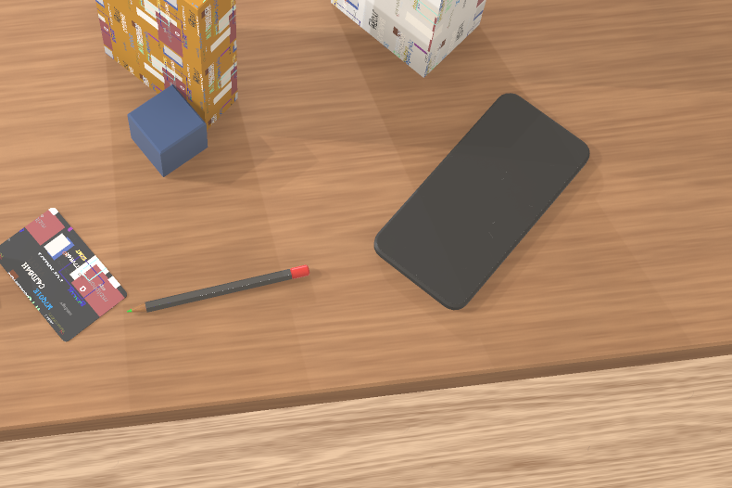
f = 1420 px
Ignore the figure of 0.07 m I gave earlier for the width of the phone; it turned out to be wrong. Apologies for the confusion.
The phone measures 0.08 m across.
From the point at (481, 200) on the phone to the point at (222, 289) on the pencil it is 0.19 m.
